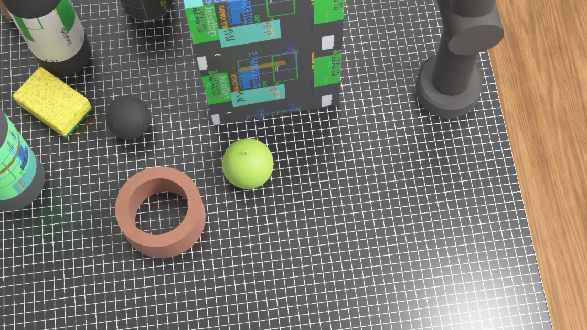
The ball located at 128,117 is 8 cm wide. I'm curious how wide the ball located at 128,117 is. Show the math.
Physical size: about 8.0 cm (as stated)
So the width is 8.0 cm.
